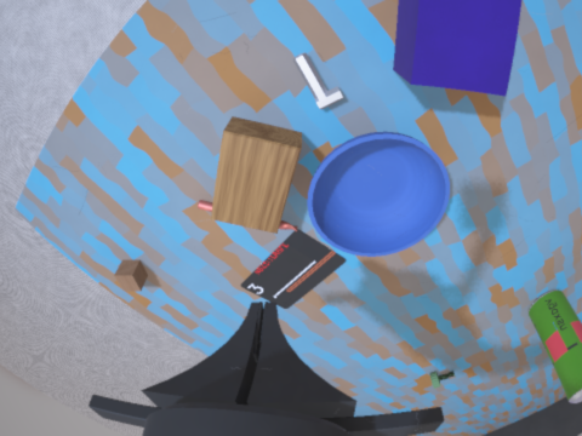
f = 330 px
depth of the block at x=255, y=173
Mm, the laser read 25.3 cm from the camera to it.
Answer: Depth: 25.3 cm.
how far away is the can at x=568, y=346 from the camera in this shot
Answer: The depth is 30.8 cm.
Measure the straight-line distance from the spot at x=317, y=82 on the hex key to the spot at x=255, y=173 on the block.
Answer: 8.4 cm
